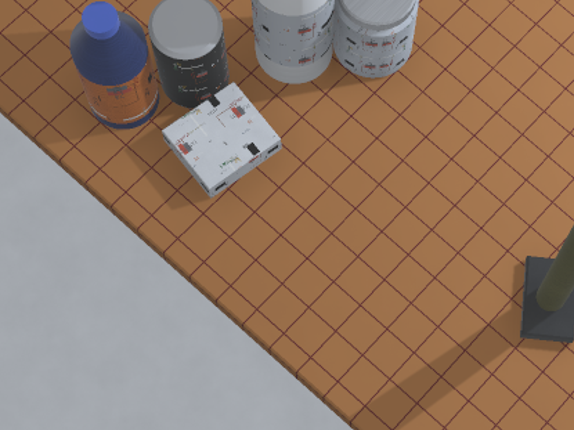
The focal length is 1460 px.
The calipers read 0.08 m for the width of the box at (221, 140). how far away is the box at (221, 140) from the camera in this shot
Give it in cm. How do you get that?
True span = 8.0 cm (as stated)
Endpoints: (185, 165), (258, 113)
Span in the image = √((258 − 185)² + (165 − 113)²) = 90 px
Depth = focal length × true span / span in the image = 1460 × 8.0 / 90 = 129.8 cm
